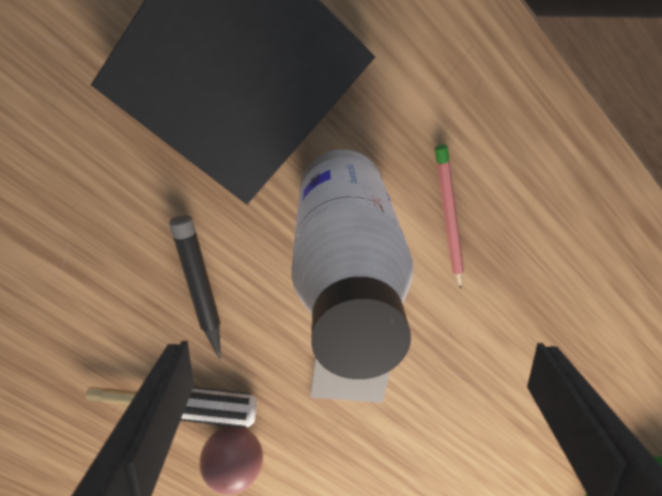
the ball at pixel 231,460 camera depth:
30.1 centimeters
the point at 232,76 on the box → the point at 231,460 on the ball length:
23.5 centimeters
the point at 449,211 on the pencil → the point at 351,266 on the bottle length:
12.6 centimeters
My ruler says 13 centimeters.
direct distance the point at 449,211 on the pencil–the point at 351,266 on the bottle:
13 centimeters
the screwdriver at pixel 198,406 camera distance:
31.2 centimeters
